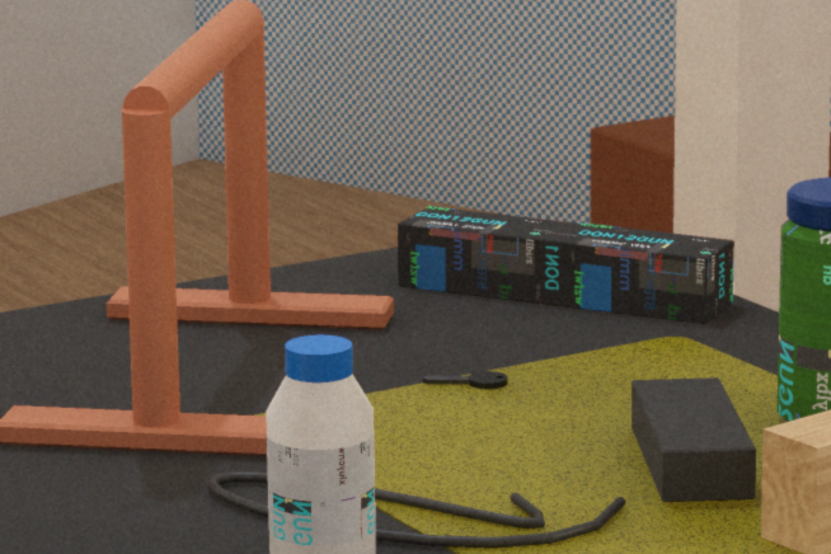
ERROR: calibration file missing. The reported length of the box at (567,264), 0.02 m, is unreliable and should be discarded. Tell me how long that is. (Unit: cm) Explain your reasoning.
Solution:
Distance ≈ 185.7 cm
Endpoints: (398, 246), (733, 283)
Size in pixels = √((733 − 398)² + (283 − 246)²) = 337 px
Focal length ≈ 3230 px
Physical size = distance × size in pixels / focal length = 185.7 × 337 / 3230 = 19.4 cm
